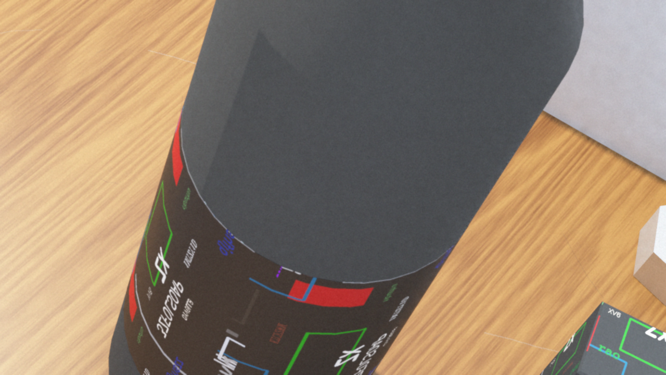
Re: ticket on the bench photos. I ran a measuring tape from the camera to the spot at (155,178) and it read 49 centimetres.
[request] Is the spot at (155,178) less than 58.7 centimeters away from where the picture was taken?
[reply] yes
